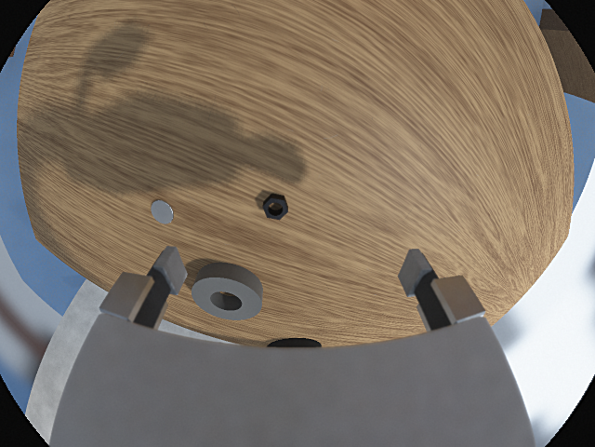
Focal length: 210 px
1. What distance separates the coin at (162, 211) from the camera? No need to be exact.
15 centimetres.
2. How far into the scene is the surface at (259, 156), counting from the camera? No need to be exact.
13 centimetres.
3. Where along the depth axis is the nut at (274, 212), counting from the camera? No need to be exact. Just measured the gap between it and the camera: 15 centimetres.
15 centimetres.
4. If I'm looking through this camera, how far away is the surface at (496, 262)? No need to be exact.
23 centimetres.
